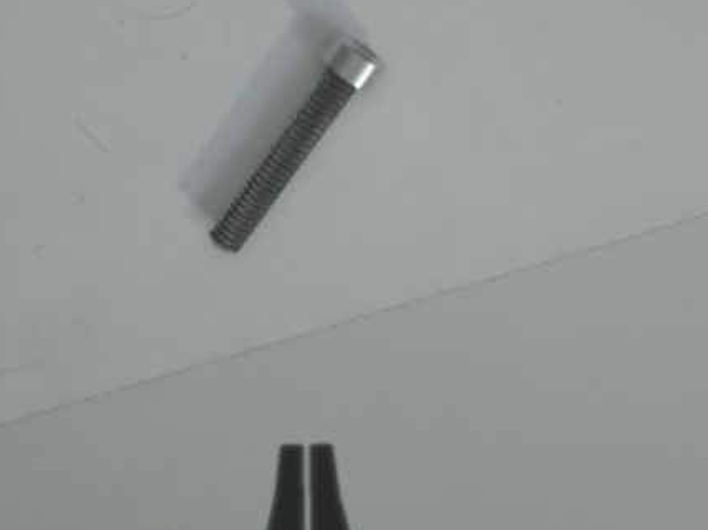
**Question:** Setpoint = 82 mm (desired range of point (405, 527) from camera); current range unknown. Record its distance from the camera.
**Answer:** 327 mm

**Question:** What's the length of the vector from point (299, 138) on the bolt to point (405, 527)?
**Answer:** 139 mm

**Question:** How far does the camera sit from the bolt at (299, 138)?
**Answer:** 257 mm

